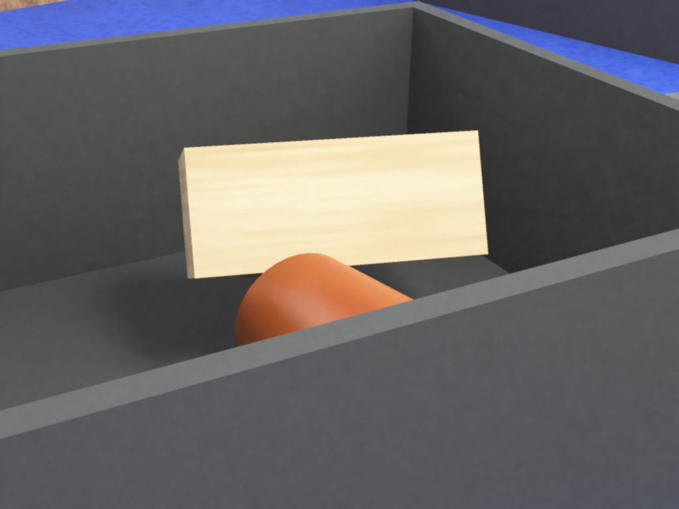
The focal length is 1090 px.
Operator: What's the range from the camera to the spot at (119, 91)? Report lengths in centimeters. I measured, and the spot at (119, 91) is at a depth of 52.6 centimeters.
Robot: 52.6 centimeters
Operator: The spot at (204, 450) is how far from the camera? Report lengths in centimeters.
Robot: approximately 26.3 centimeters
